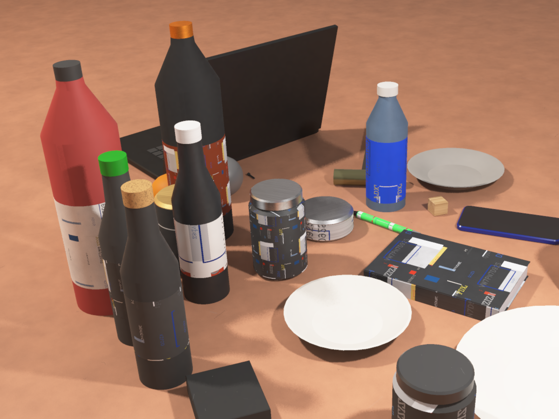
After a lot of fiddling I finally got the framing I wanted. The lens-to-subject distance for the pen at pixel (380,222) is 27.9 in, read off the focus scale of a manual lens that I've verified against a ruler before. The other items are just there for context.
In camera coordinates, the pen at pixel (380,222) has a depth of 27.9 in.
